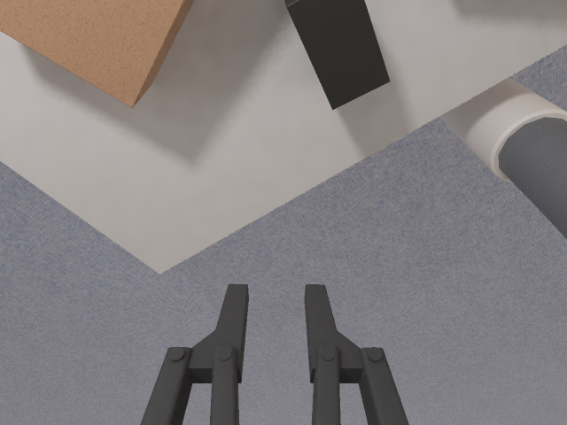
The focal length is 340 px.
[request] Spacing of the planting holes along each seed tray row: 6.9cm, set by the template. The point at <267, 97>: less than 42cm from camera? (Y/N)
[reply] Y
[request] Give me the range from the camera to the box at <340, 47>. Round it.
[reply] approximately 26cm
